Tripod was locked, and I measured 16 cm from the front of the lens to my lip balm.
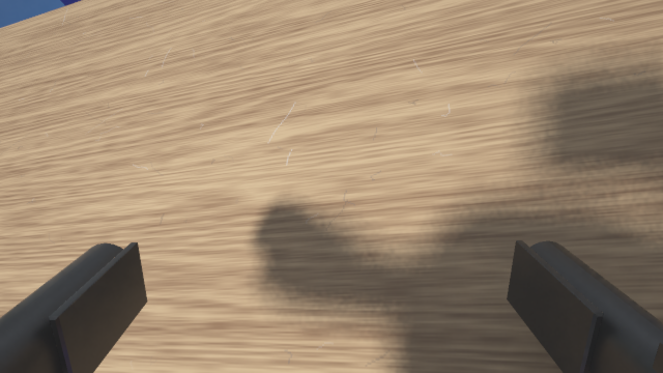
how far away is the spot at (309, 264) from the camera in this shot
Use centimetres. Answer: About 13.4 cm.
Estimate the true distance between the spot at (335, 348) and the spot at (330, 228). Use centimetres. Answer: They're about 4.1 cm apart.
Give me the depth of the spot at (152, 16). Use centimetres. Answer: It's 29 cm away.
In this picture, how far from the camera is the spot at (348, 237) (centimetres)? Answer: Maybe 13.5 cm.
